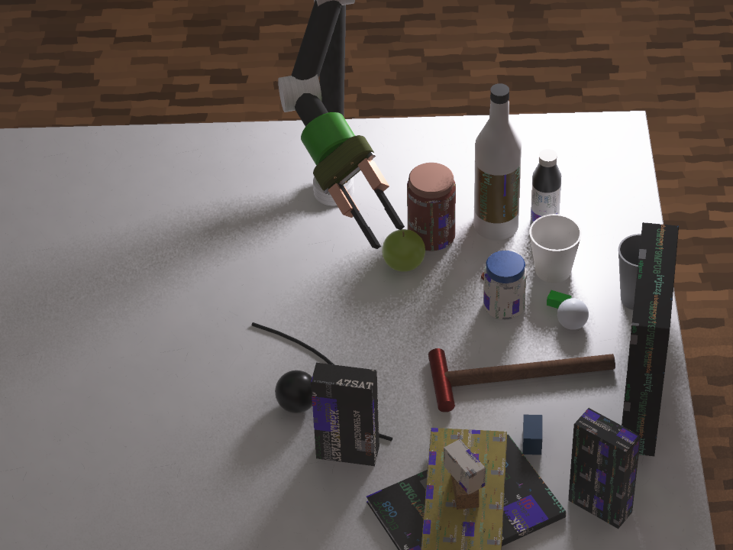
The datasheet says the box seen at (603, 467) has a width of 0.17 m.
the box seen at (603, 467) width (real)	0.17 m.
